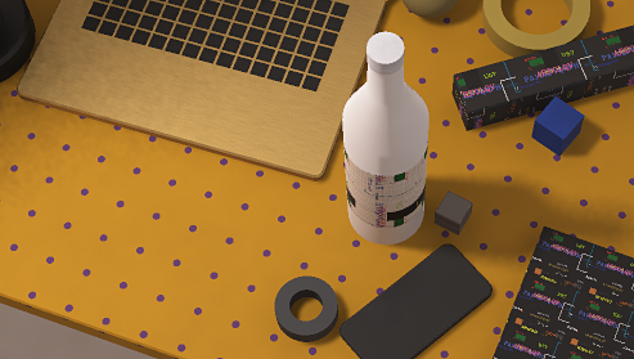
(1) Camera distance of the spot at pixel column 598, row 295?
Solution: 128 cm
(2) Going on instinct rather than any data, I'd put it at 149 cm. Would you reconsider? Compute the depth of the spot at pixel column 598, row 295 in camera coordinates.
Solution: 128 cm
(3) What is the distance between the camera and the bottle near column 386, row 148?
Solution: 116 cm
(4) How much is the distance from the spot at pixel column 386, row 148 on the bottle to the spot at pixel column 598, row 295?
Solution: 28 cm
